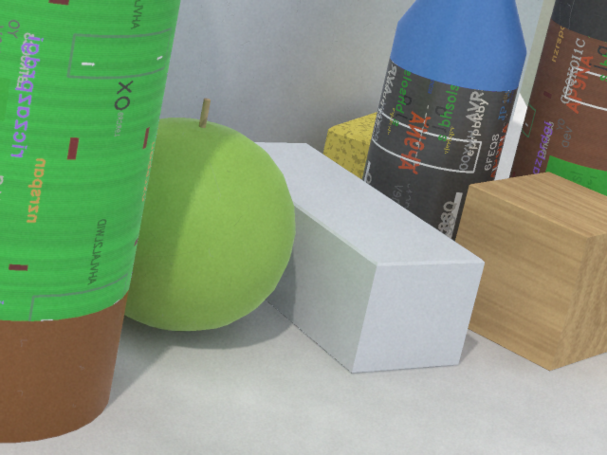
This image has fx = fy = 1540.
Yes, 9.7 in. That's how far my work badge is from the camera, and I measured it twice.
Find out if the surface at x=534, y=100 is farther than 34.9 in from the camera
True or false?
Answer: False.
